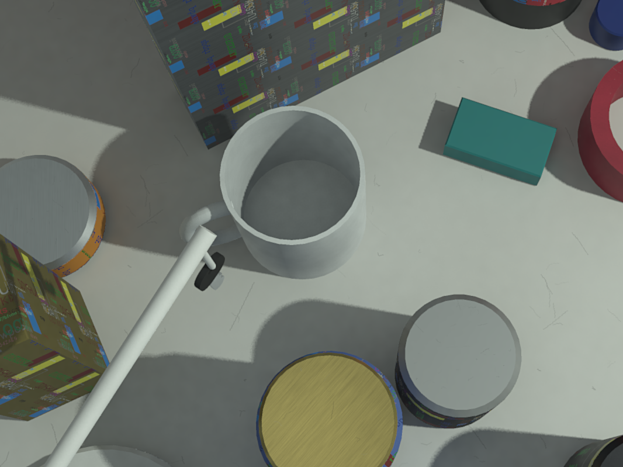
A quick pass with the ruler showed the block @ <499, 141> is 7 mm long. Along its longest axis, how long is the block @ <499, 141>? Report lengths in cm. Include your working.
7 mm can't be right, so I'll go by the picture.
Distance from the camera ~ 75.8 cm
Edges: (452, 125), (547, 157)
Span in pixels = sqrt((547 - 452)**2 + (157 - 125)**2) = 100 px
Focal length ~ 1060 px
Physical span = distance from the camera * span in pixels / focal length = 75.8 * 100 / 1060 = 7.2 cm
